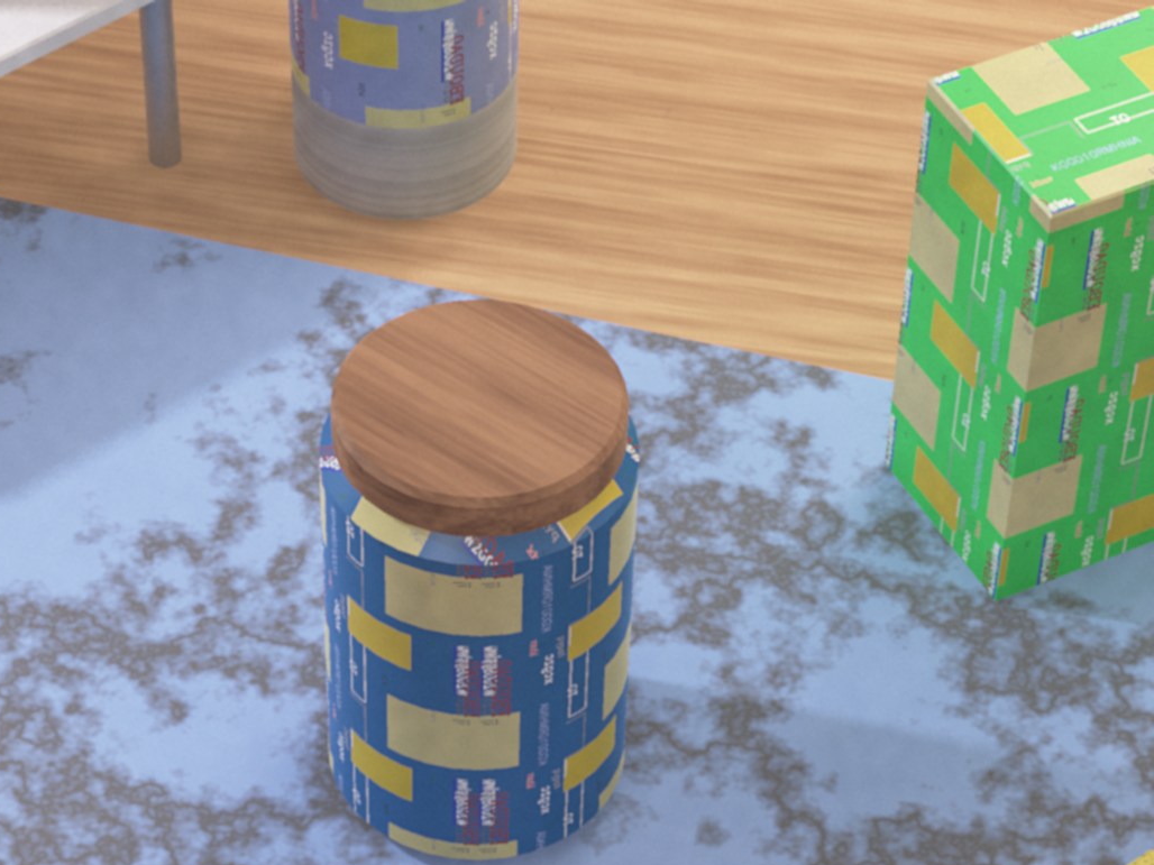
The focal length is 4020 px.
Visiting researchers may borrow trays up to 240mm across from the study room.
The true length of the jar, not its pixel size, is 163mm.
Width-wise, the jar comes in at 84mm.
